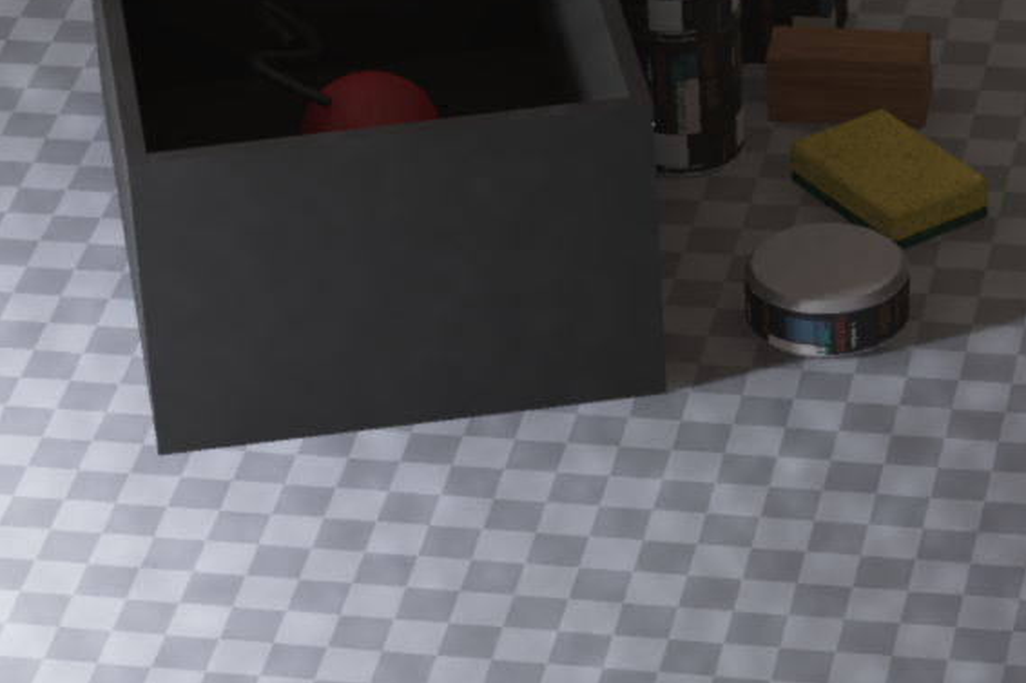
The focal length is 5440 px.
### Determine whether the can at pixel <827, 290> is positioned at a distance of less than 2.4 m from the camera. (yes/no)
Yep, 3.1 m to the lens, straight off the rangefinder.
No

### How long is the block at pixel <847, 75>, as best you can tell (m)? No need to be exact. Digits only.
0.1

